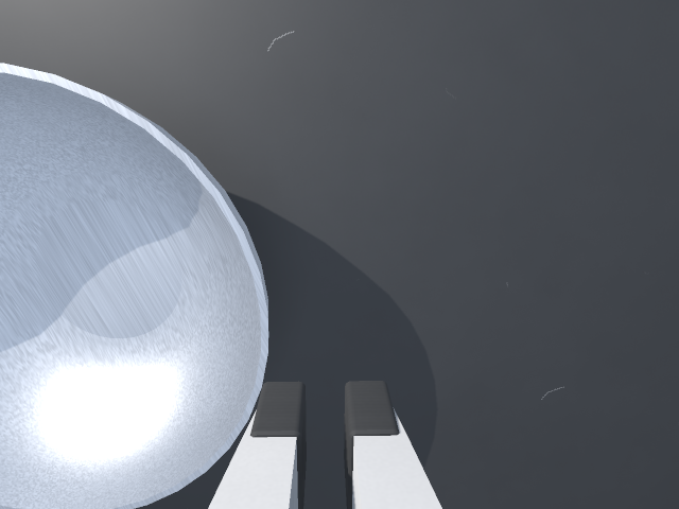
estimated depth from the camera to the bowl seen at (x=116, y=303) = 23.8 cm
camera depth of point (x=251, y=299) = 20.1 cm
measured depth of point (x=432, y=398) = 26 cm
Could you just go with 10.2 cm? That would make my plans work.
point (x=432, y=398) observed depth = 26 cm
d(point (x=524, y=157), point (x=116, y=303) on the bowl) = 23.3 cm
